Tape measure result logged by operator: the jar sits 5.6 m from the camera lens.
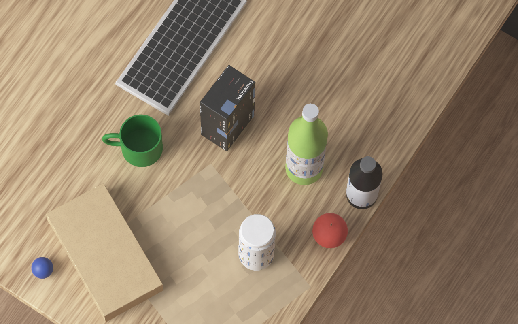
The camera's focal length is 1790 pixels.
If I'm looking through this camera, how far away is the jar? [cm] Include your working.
Depth ≈ 560.0 cm (as stated)
Answer: 560.0 cm
